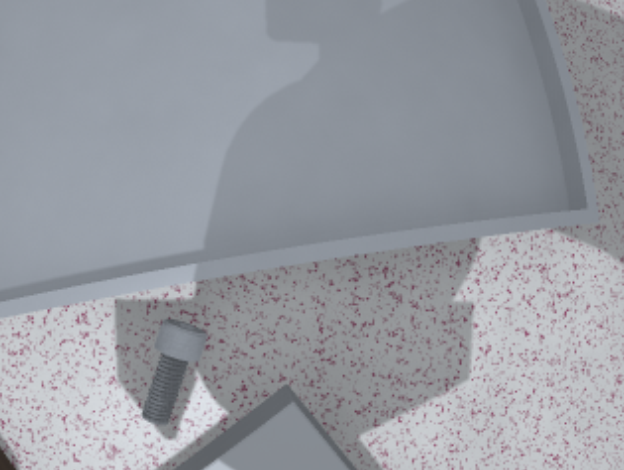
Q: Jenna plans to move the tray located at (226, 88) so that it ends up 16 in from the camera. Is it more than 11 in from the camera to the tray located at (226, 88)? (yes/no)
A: No.
